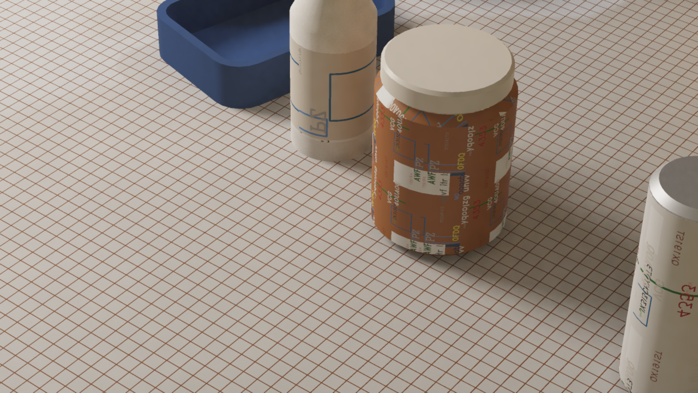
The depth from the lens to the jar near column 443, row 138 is 0.86 m.
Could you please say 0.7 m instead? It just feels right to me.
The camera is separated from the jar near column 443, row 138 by 0.86 m.
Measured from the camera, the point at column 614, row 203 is 0.96 m away.
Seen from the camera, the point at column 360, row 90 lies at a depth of 0.97 m.
